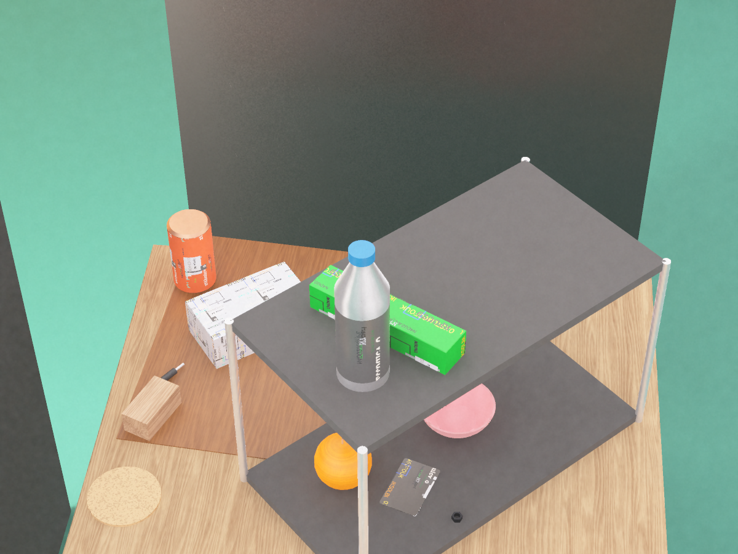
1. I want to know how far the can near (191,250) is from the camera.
Around 2.27 m
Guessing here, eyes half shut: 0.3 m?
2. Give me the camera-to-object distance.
Around 2.27 m
